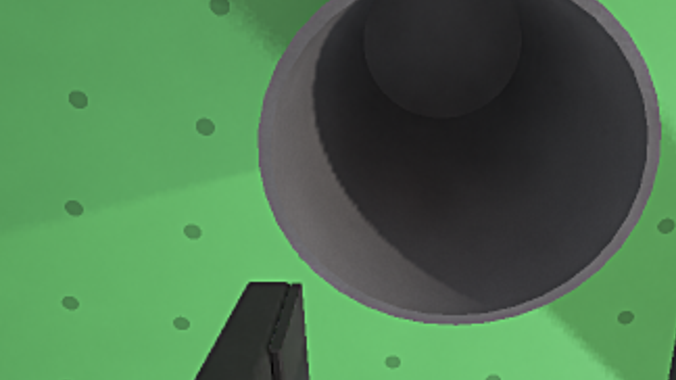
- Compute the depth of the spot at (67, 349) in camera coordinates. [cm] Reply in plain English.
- It's about 33.3 centimetres away.
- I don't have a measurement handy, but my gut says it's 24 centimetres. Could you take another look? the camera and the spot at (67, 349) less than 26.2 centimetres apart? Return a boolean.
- False
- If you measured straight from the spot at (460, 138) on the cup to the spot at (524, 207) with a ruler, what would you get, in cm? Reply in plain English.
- 5.5 centimetres or so.
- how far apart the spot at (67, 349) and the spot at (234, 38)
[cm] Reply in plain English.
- The distance is about 16.9 centimetres.
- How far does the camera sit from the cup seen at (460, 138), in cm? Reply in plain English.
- Estimated at 24.5 centimetres.
